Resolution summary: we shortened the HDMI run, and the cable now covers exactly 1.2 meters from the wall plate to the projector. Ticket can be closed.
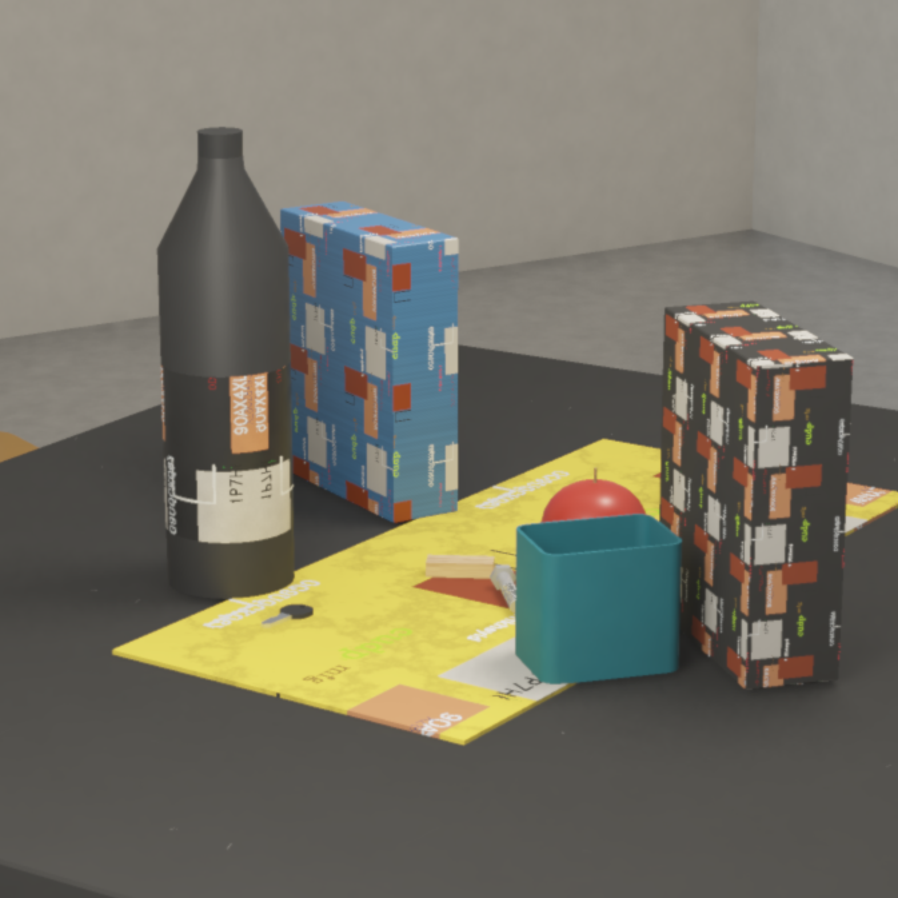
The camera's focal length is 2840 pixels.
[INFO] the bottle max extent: 0.32 meters
